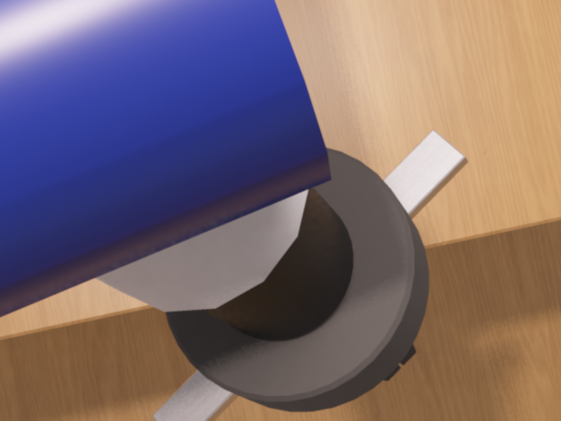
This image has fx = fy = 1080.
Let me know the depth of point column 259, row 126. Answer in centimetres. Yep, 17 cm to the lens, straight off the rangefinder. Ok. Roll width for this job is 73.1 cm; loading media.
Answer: 17
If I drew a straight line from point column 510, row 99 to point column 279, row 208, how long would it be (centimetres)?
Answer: 42
